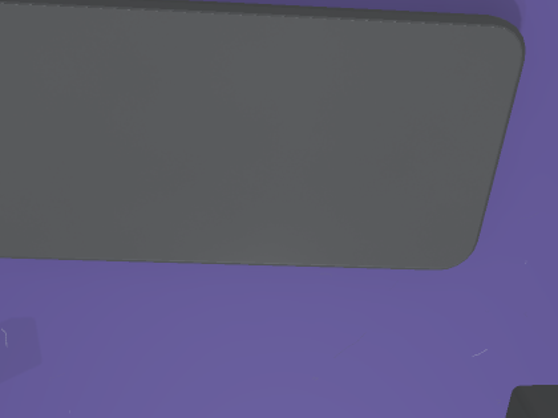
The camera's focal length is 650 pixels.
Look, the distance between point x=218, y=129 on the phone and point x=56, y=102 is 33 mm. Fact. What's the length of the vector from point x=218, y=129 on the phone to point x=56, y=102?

A straight line from point x=218, y=129 on the phone to point x=56, y=102 would be 33 mm long.

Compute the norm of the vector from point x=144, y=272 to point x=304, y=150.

Between point x=144, y=272 and point x=304, y=150, the distance is 50 mm.

